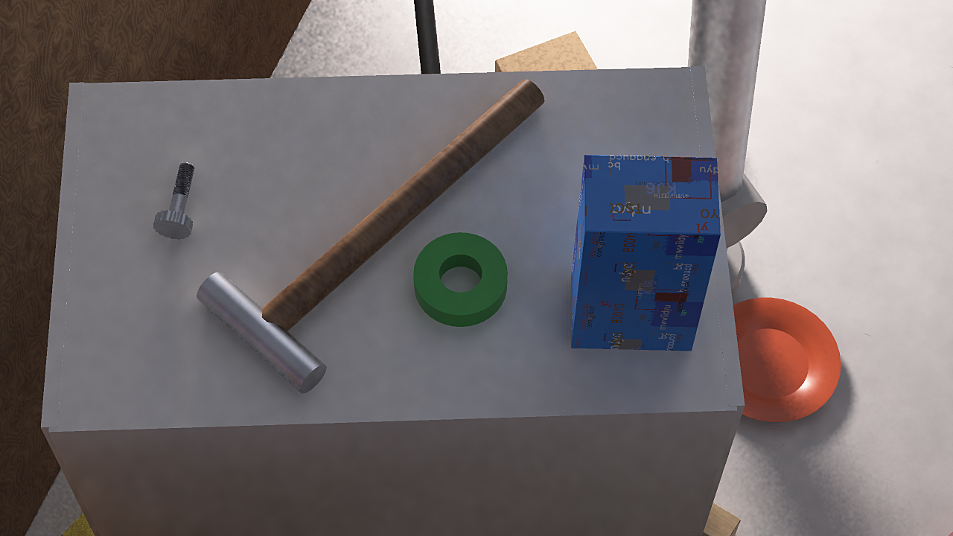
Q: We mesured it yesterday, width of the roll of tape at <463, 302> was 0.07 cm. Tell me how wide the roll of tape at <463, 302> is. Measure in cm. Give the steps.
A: 0.07 cm can't be right, so I'll go by the picture.
Distance from the camera ≈ 135.7 cm
Opposite edges: (414, 279), (507, 279)
Size in the image = 507 - 414 = 93 px
Focal length ≈ 1840 px
Actual size = distance from the camera * size in the image / focal length = 135.7 * 93 / 1840 = 6.9 cm
